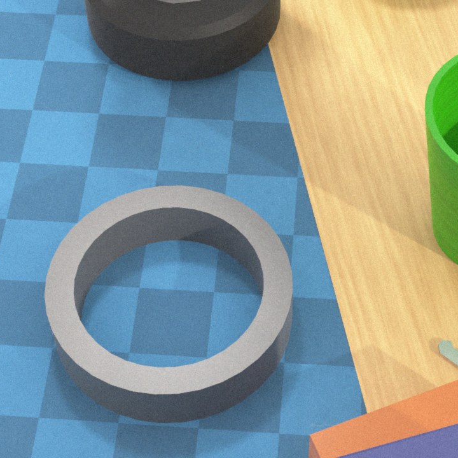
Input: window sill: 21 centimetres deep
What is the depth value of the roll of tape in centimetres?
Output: 52.2
